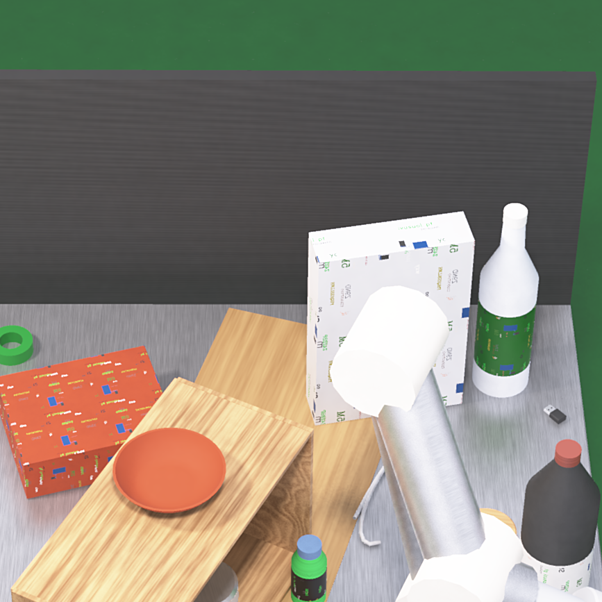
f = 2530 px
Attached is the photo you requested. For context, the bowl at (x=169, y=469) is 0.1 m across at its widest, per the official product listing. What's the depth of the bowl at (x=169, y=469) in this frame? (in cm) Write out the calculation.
Actual span ≈ 10.0 cm (given)
Opposite edges: (112, 470), (225, 470)
Apparent span = 225 - 112 = 113 px
Distance from the camera = focal length × actual span / apparent span = 2530 × 10.0 / 113 = 223.9 cm
